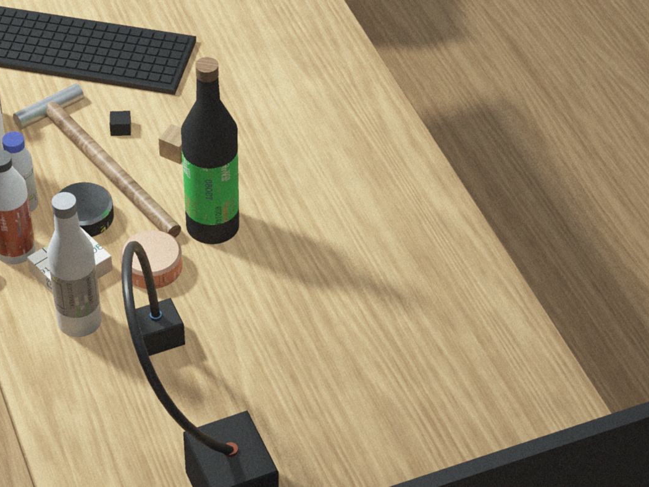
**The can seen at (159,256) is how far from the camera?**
2.24 m

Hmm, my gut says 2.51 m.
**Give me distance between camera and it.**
2.24 m

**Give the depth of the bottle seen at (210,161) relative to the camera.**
2.18 m

